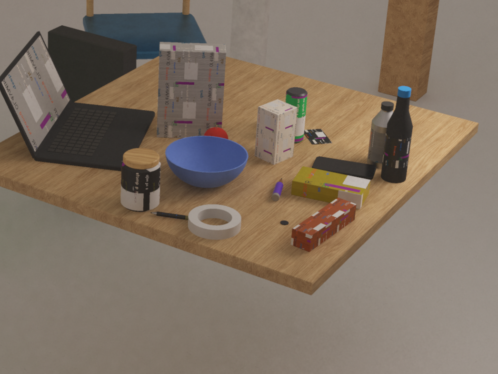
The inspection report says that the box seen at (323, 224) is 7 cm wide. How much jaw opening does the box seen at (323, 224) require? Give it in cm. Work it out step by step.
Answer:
Real size ≈ 7.0 cm (your figure)
So the width is 7.0 cm.
